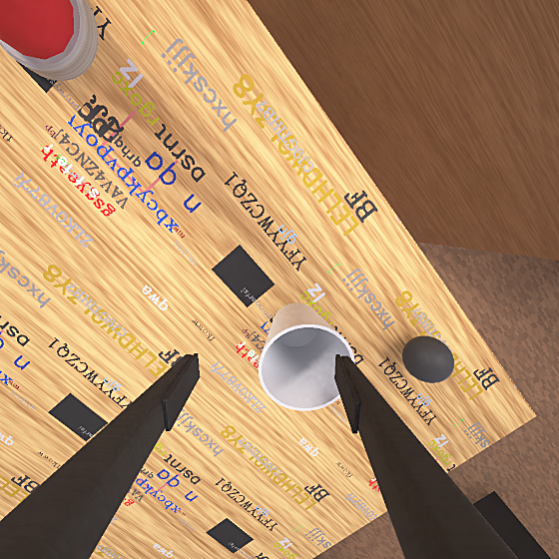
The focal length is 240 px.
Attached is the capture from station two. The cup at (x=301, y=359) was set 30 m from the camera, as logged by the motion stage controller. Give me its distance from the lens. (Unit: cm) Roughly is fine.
Roughly 30 centimetres. The 30 m figure must have the wrong number or unit.
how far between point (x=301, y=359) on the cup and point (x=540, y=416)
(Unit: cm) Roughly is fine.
Straight line: 208 centimetres.
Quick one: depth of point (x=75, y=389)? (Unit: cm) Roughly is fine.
The depth is 33 centimetres.
